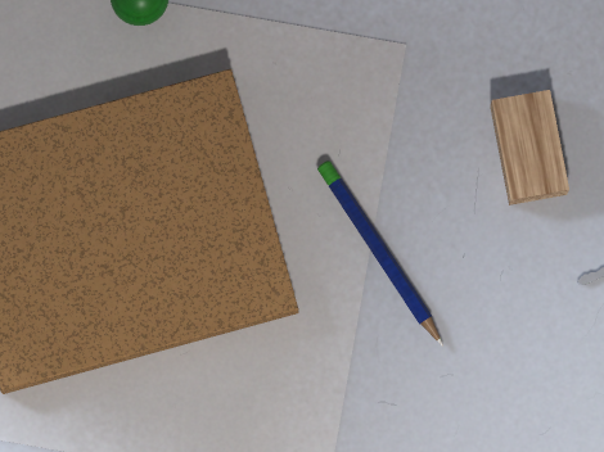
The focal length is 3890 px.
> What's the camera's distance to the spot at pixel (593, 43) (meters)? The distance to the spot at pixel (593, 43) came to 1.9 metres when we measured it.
1.9
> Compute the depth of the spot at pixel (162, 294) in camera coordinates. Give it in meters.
1.86
